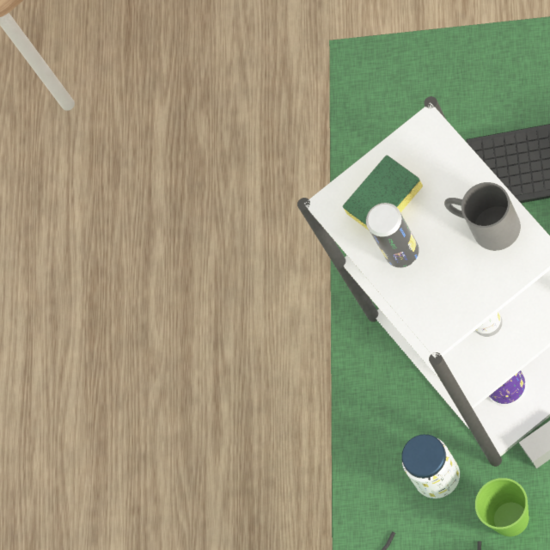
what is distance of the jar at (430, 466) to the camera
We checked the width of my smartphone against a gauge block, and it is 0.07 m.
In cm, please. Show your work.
True size ~ 7.4 cm
Edge pixels: (411, 478), (449, 453)
Size in pixels = sqrt((449 - 411)**2 + (478 - 453)**2) = 45 px
Focal length ~ 3120 px
Depth = focal length * true size / size in pixels = 3120 * 7.4 / 45 = 513.1 cm
